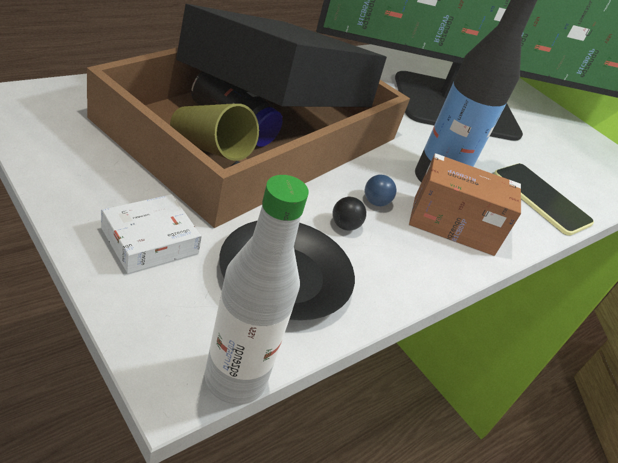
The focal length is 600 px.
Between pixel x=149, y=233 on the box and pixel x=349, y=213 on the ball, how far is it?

24 centimeters

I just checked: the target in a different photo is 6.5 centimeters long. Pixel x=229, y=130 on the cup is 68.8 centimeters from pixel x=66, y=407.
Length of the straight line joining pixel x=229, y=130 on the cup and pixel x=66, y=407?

68.8 centimeters

